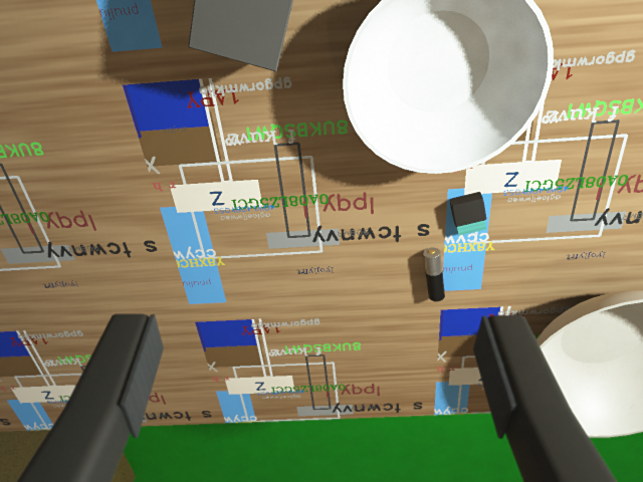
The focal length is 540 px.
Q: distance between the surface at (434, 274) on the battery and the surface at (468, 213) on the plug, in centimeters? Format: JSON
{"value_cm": 6.3}
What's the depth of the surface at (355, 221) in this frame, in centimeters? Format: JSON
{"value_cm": 44.5}
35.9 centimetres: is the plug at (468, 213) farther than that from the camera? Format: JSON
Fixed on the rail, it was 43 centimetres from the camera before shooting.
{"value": true}
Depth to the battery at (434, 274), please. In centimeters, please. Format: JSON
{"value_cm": 46.3}
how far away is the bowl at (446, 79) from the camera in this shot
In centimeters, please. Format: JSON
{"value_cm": 37.4}
